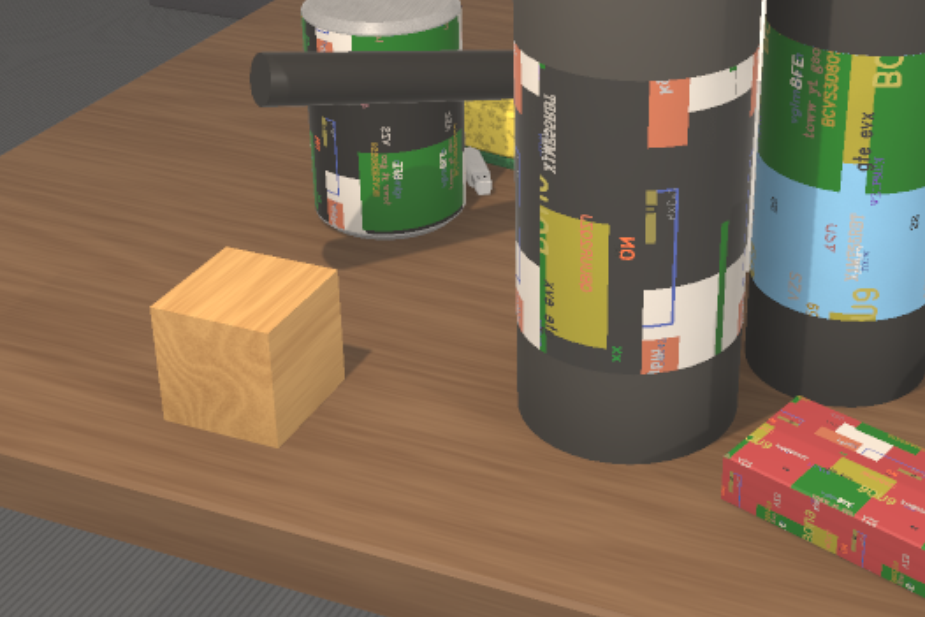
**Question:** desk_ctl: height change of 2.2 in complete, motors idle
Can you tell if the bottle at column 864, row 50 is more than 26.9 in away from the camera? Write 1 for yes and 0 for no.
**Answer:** 0

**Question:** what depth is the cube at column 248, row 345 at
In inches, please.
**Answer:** approx. 22.1 in

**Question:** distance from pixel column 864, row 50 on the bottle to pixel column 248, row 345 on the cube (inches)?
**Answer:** approx. 9.8 in

